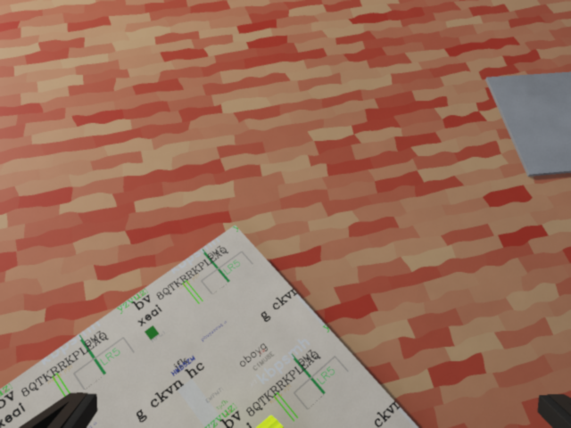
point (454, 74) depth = 39 centimetres
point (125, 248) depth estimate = 30 centimetres
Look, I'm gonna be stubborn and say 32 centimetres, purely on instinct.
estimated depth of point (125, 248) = 30 centimetres
